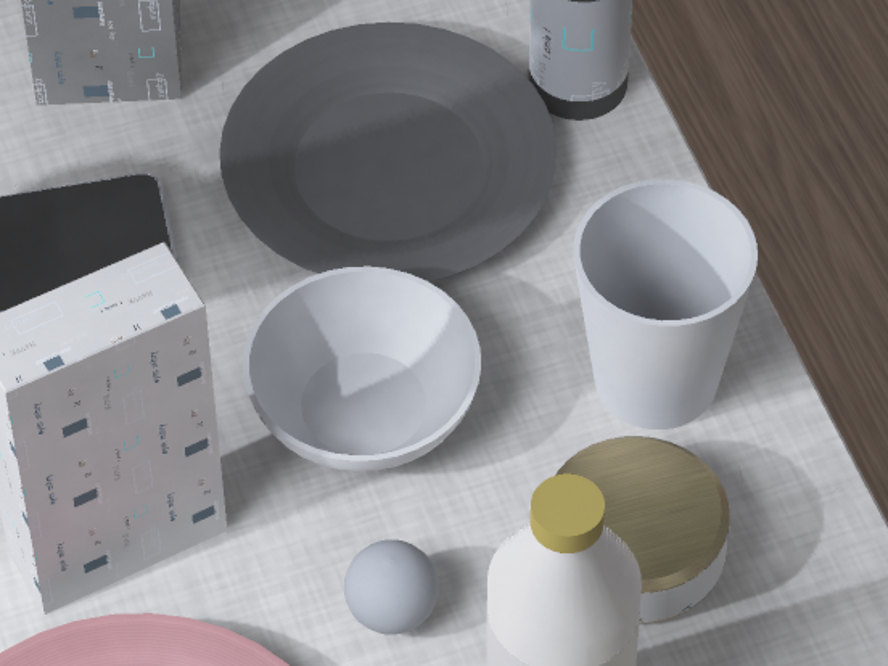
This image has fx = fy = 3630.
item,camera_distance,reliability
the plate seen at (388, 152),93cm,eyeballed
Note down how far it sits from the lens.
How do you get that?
Actual size ≈ 16.6 cm
Edges: (222, 137), (555, 161)
Size in the image = √((555 - 222)² + (161 - 137)²) = 334 px
Depth = focal length · actual size / size in the image = 3630 · 16.6 / 334 = 180.4 cm
